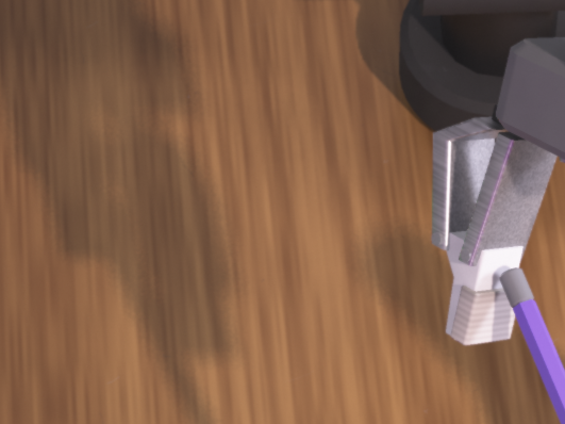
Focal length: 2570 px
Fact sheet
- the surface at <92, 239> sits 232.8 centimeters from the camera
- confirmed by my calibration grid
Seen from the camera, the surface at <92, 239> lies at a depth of 232.8 centimeters.
